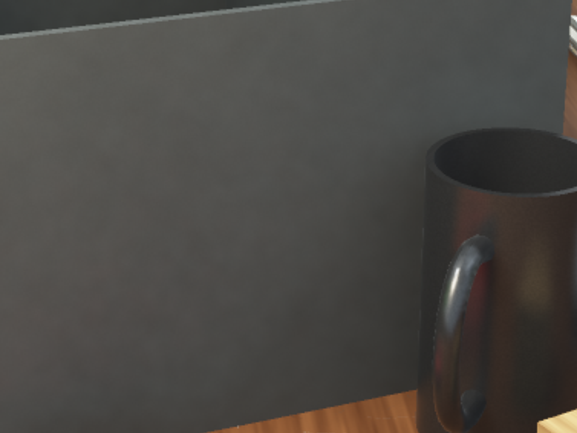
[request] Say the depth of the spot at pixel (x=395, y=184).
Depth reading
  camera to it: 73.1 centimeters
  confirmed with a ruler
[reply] 73.1 centimeters
